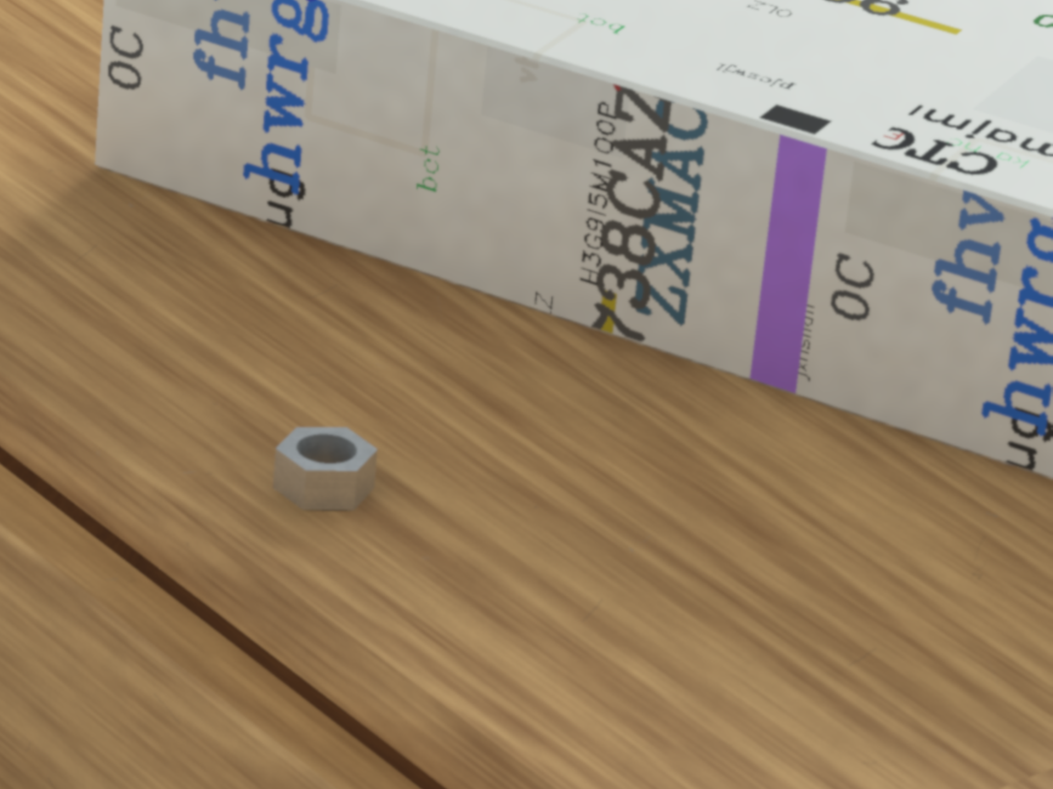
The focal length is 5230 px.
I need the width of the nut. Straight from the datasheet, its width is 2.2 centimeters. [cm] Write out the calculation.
Actual span: about 2.2 cm, as given
There's nothing to calculate: the width is 2.2 cm.
